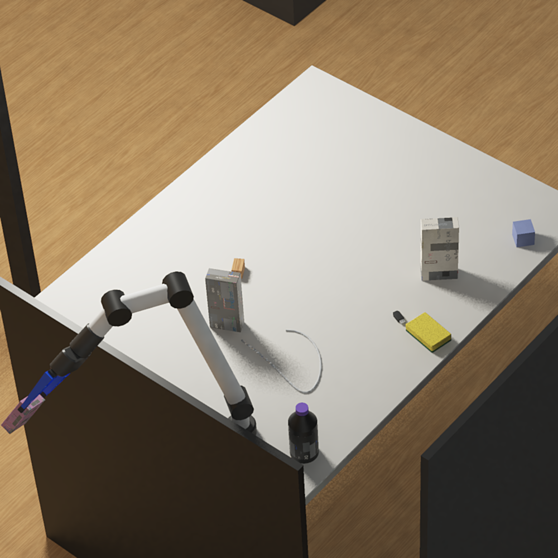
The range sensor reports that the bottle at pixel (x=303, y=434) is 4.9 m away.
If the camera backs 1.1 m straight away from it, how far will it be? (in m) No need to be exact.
6 m
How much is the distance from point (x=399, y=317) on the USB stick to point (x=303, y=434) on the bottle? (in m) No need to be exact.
~0.5 m
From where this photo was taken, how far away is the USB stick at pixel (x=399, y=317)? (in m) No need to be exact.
~5.3 m
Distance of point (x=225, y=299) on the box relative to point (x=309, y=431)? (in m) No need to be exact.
~0.5 m
